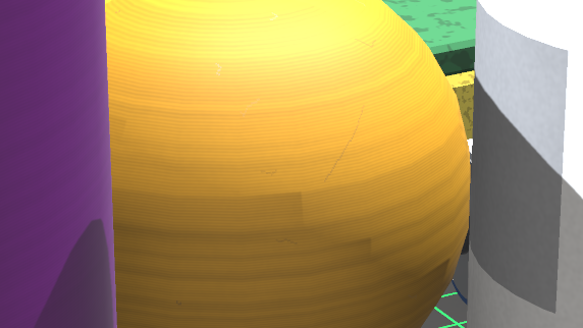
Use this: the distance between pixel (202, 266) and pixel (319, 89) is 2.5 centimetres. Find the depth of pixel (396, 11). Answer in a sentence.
The distance between the lens and pixel (396, 11) is 36 centimetres.
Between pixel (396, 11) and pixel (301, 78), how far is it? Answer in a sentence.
The vector from pixel (301, 78) to pixel (396, 11) has a length of 11.5 centimetres.
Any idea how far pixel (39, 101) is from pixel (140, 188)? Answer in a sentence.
Going straight from pixel (39, 101) to pixel (140, 188) covers 4.6 centimetres.
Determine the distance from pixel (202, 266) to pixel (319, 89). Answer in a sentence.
The direct distance between pixel (202, 266) and pixel (319, 89) works out to 2.5 centimetres.
